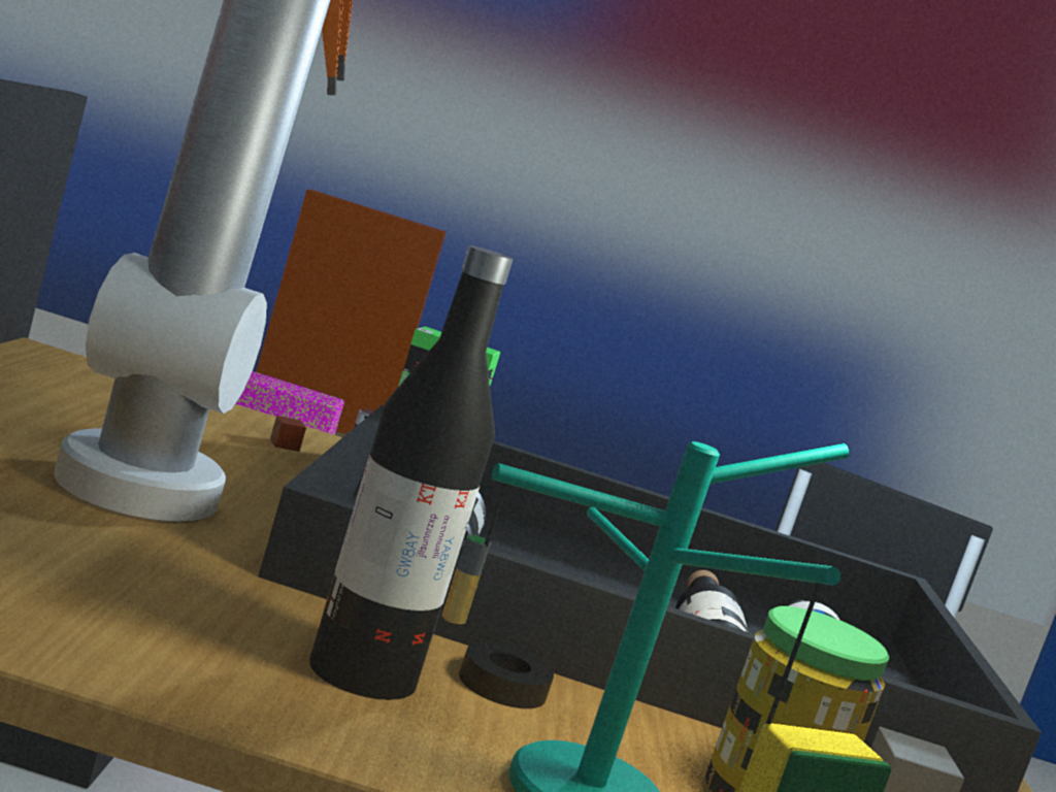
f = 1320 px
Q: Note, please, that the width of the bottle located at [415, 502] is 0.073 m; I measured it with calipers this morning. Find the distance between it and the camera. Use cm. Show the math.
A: Real size = 7.3 cm (given)
Endpoints: (370, 456), (477, 488)
Size in pixels = sqrt((477 - 370)^2 + (488 - 456)^2) = 112 px
Depth = focal length * real size / size in pixels = 1320 * 7.3 / 112 = 86.0 cm
